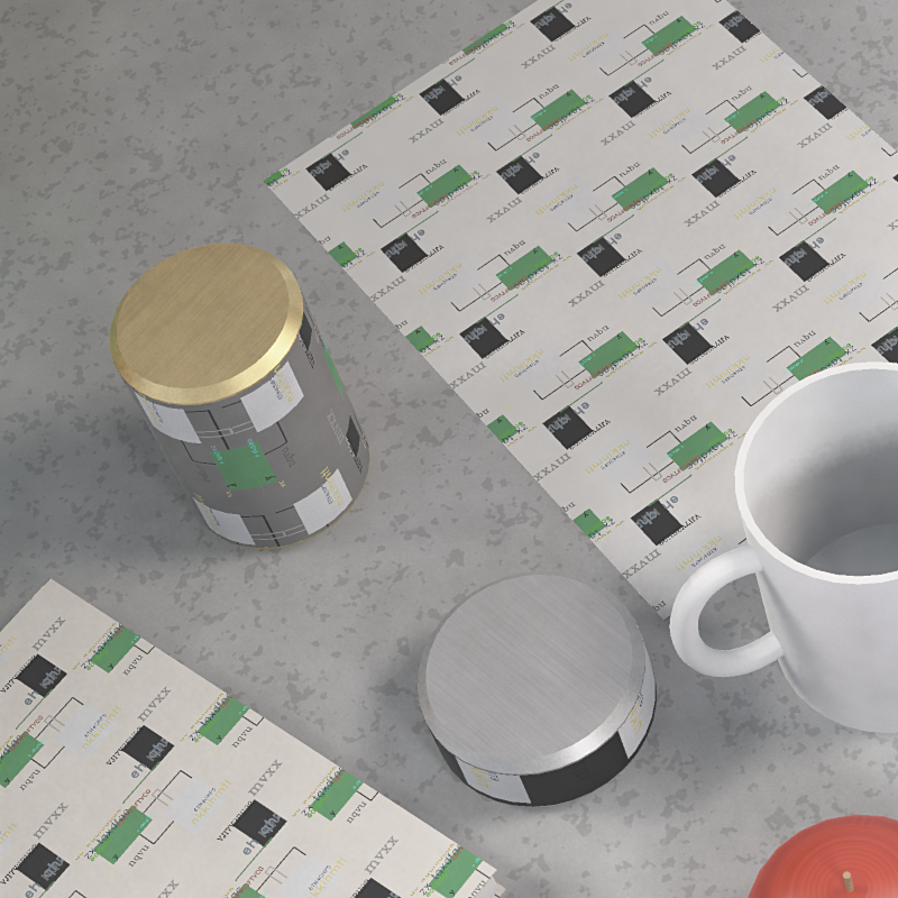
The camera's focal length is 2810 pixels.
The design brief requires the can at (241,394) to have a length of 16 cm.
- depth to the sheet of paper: 116.8 cm
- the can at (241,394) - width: 7.2 cm
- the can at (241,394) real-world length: 12.5 cm
